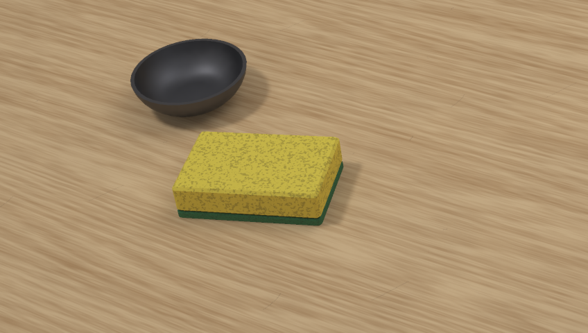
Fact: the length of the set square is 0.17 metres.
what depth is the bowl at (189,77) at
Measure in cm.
116.9 centimetres.

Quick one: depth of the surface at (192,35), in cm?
122.9 centimetres.

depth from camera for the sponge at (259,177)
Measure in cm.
101.4 centimetres.

